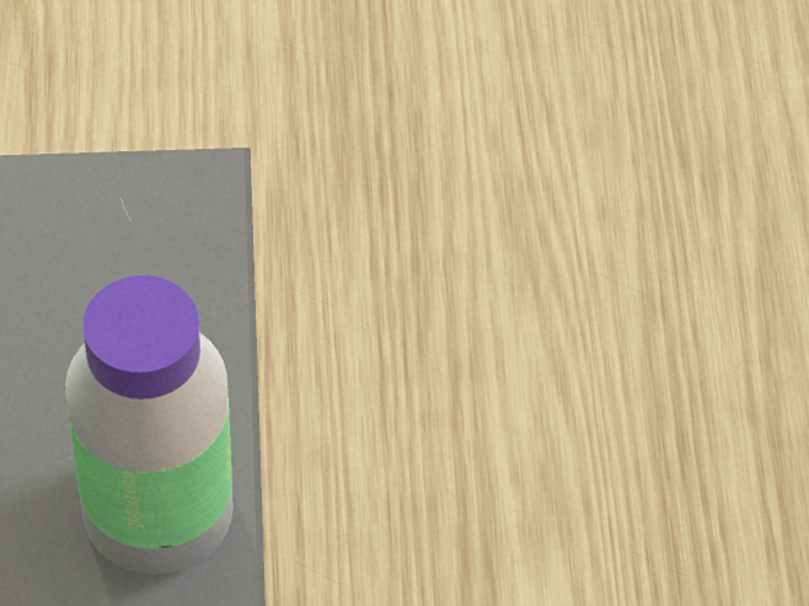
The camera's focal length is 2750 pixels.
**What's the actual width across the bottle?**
Looks like 4.2 cm.

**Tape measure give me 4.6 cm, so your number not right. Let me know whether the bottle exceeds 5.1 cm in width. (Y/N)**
N

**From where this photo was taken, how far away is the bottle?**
The camera is 78.2 cm from the bottle.

